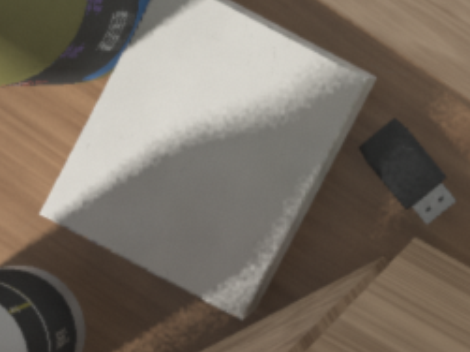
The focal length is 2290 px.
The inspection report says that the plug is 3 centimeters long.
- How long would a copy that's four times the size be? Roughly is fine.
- Going by the figure you gave, it's 12 centimeters.
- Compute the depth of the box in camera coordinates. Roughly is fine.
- Relative to the camera, the box sits at a depth of 66 centimeters.
